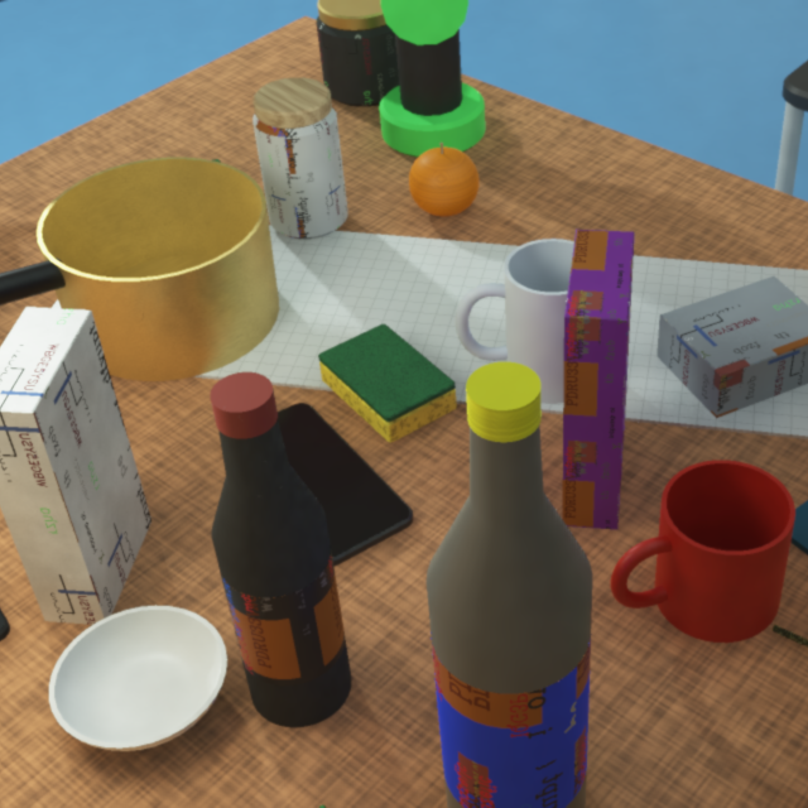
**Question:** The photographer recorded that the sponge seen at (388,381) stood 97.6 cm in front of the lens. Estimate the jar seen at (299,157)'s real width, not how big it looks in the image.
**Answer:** 6.9 cm

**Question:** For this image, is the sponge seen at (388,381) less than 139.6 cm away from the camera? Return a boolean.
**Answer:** true

